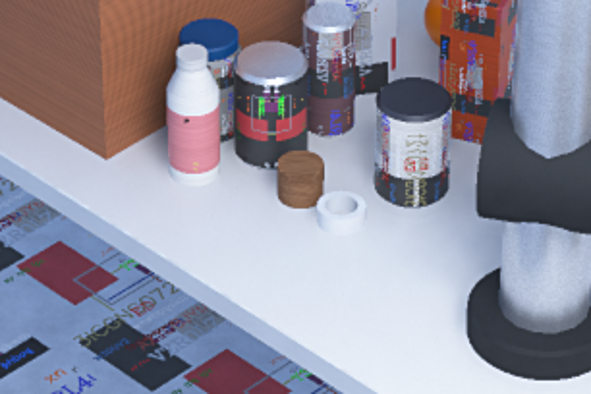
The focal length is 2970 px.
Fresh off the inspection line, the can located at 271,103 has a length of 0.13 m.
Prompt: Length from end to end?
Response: 0.13 m.

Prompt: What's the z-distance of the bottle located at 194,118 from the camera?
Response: About 2.97 m.

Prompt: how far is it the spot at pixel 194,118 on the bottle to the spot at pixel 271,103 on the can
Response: About 0.08 m.

